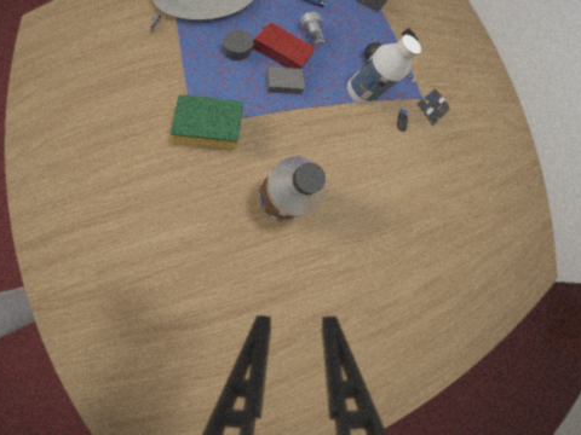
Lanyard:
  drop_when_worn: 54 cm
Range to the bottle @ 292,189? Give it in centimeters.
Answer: 27.9
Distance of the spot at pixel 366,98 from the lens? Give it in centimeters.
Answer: 41.8
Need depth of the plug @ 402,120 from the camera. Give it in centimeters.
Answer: 45.1
